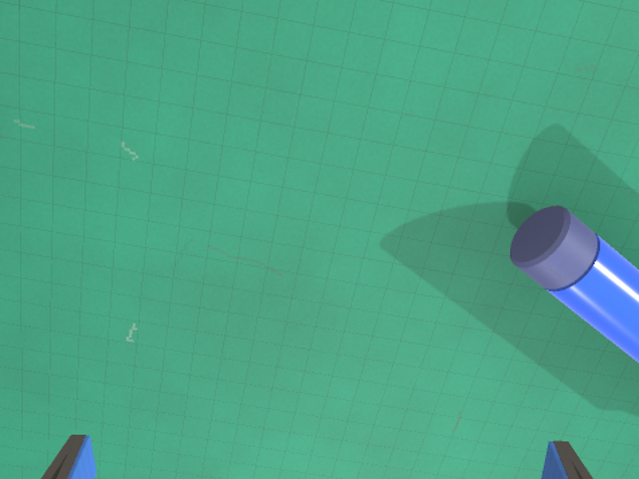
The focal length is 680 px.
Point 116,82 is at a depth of 0.161 m.
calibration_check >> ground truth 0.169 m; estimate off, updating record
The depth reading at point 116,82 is 0.169 m.
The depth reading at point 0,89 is 0.17 m.
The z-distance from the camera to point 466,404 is 0.221 m.
